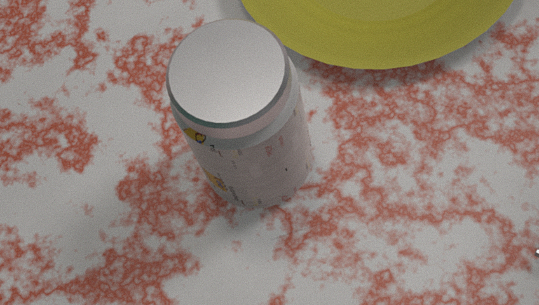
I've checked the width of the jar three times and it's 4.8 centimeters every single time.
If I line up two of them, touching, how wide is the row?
9.6 centimeters
